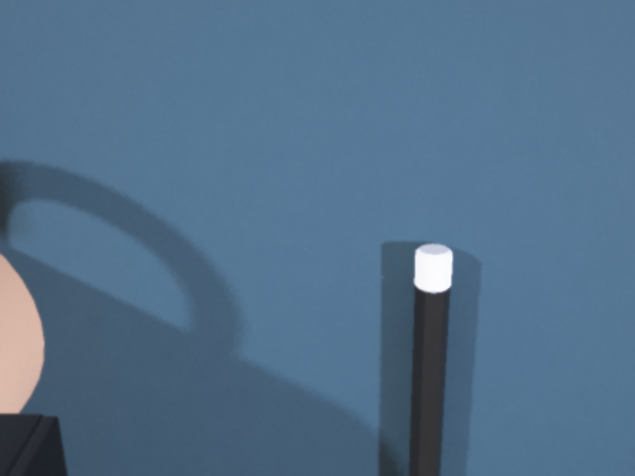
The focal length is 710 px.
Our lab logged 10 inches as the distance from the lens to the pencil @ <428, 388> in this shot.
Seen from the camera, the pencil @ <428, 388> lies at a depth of 10 inches.
